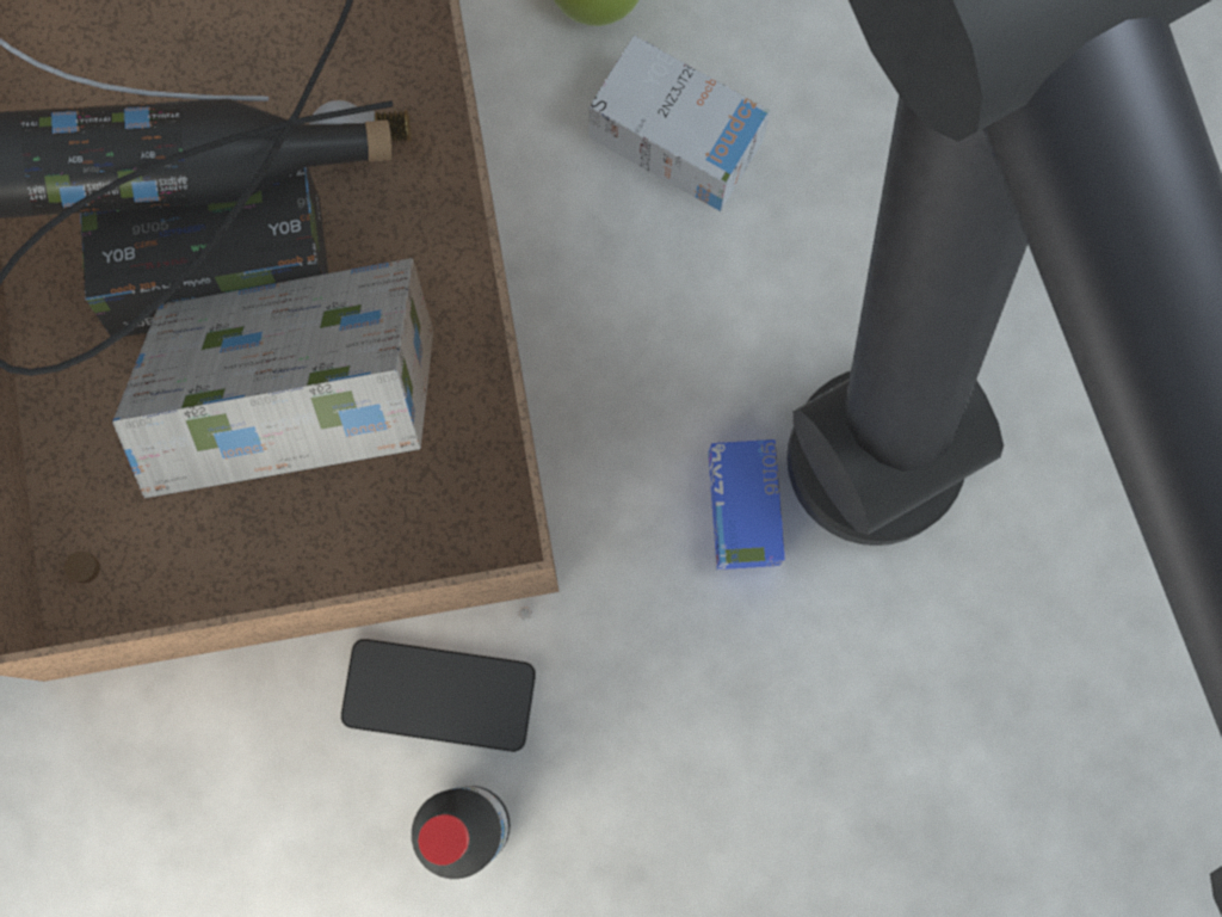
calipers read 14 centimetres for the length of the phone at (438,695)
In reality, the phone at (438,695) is 7 centimetres wide.
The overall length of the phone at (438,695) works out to 14 centimetres.
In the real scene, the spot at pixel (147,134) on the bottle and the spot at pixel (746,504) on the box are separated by 51 centimetres, point to point.
